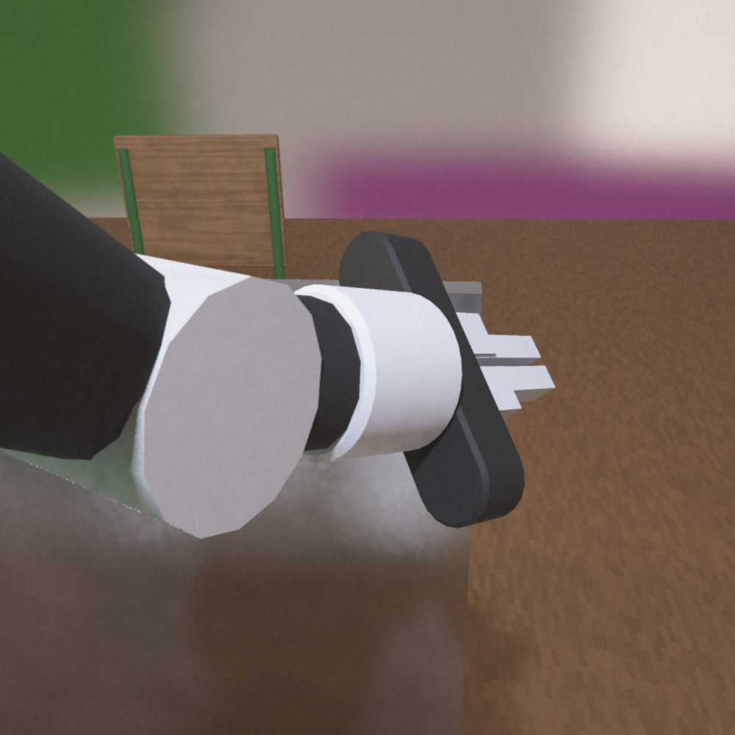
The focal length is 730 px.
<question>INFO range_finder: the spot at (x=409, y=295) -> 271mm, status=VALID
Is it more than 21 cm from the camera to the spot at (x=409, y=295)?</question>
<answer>Yes</answer>
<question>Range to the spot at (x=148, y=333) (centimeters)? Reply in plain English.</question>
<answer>Depth: 15.8 cm.</answer>
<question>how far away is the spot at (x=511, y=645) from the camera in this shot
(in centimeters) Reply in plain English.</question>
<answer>123.4 cm from the camera.</answer>
